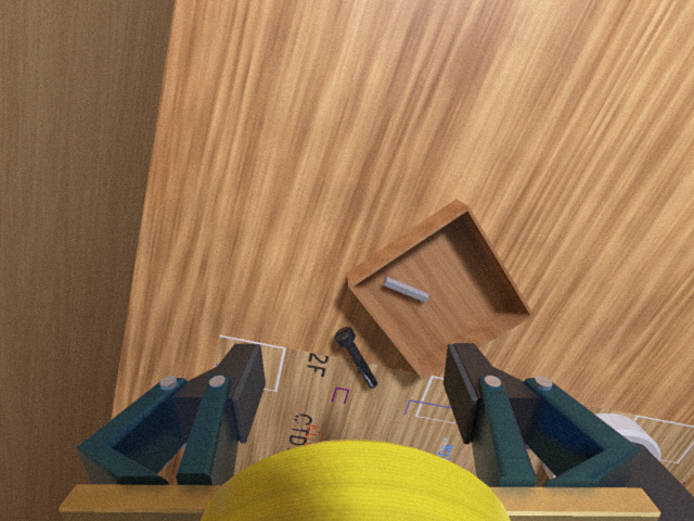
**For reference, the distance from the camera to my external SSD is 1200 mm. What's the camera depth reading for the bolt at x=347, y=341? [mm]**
243

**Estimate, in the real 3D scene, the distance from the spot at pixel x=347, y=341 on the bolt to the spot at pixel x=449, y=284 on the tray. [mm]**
84

